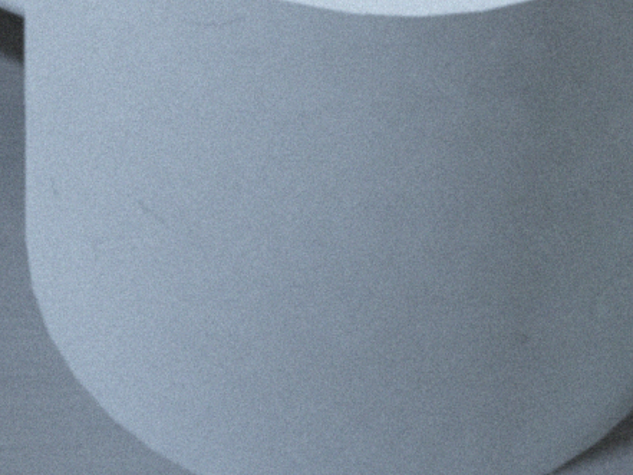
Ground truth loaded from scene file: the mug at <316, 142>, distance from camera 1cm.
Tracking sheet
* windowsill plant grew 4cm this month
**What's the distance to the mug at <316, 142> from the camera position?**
I think there's been a mix-up: it looks like 72.8cm, not 1cm.

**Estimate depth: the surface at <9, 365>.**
The depth is 79.6cm.

